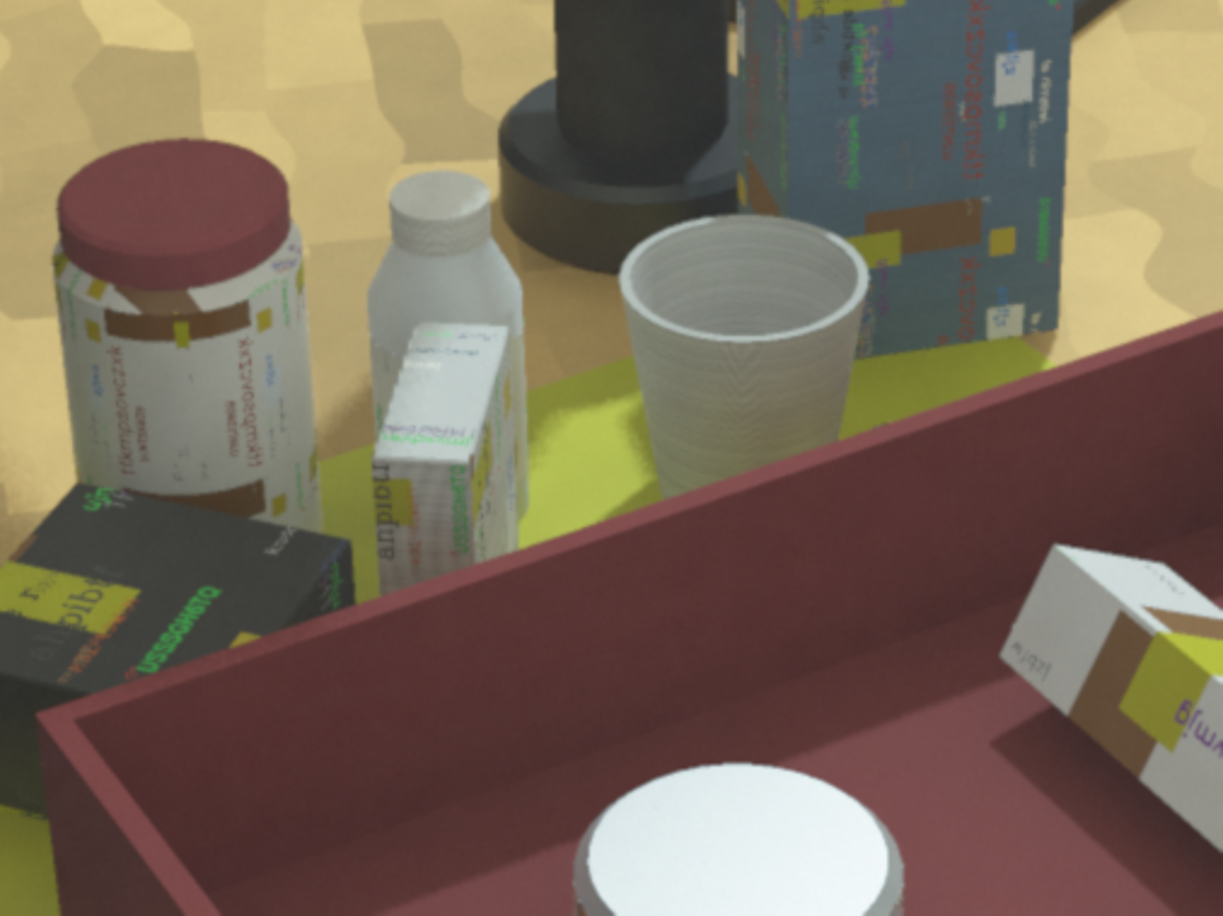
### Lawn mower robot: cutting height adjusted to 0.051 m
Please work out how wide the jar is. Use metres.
0.073

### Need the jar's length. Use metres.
0.109

